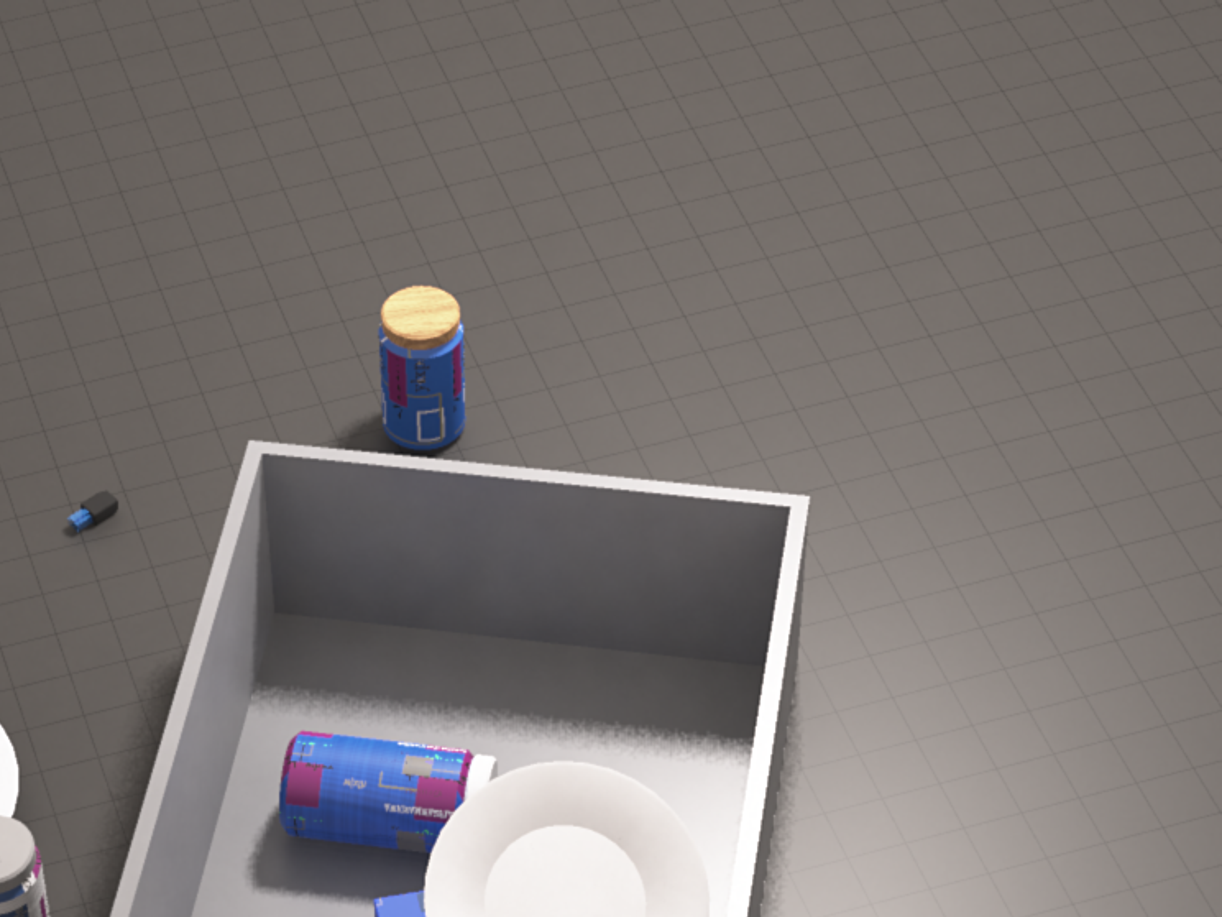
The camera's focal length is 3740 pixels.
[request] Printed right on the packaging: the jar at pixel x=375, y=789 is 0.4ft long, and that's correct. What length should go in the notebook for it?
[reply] 0.4ft
